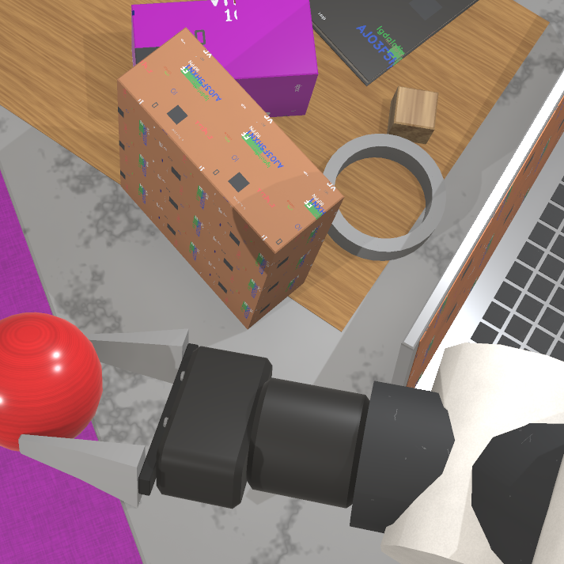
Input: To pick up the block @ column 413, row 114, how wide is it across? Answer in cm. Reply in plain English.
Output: About 3.6 centimeters across.
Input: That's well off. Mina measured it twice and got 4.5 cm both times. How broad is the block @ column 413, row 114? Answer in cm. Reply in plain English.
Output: 4.5 centimeters wide.
